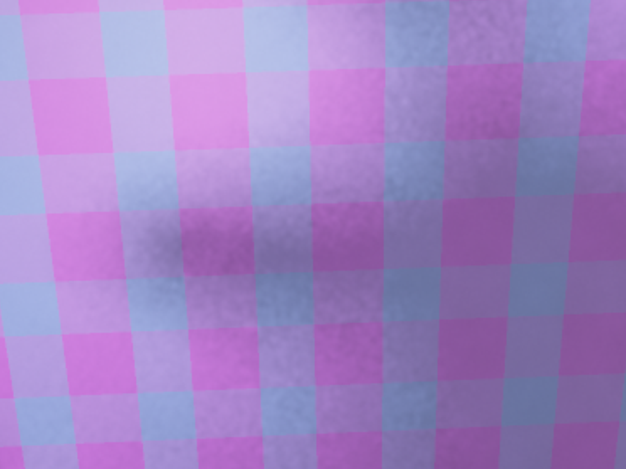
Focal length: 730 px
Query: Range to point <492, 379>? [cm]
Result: It's 26.5 centimeters away.
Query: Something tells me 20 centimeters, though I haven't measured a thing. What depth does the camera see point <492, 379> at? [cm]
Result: 26.5 centimeters from the camera.
